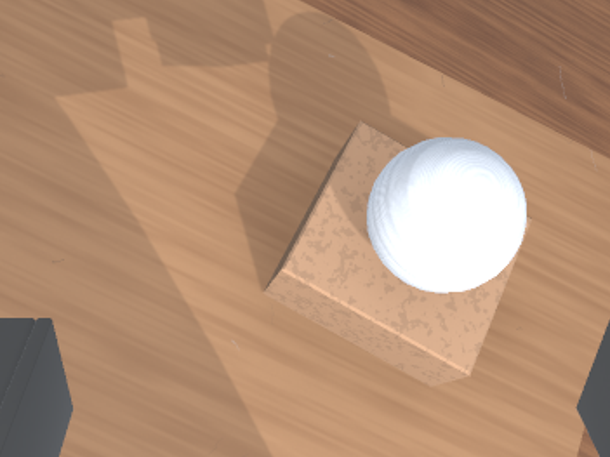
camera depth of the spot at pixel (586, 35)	30.1cm
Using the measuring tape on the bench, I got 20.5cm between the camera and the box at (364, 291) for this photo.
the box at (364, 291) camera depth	20.5cm
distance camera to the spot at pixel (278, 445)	21.2cm
